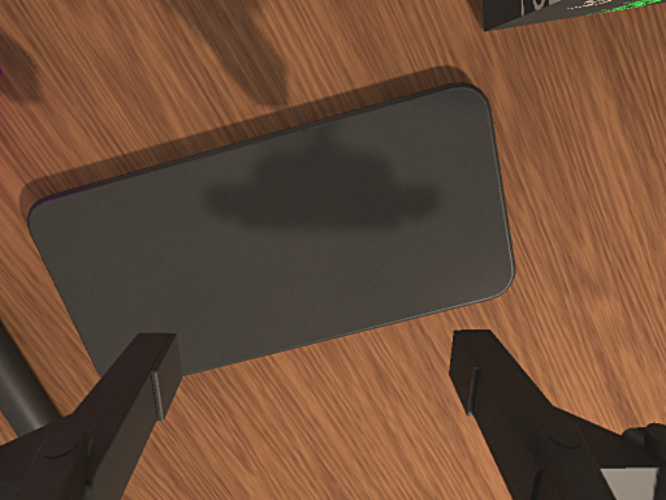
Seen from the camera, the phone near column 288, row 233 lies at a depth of 0.162 m.
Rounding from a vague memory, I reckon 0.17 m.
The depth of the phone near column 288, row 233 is 0.162 m.
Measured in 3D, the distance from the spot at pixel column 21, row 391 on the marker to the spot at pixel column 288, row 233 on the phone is 0.116 m.
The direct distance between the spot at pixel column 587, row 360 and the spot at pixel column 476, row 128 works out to 0.107 m.
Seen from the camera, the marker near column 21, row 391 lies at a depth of 0.175 m.
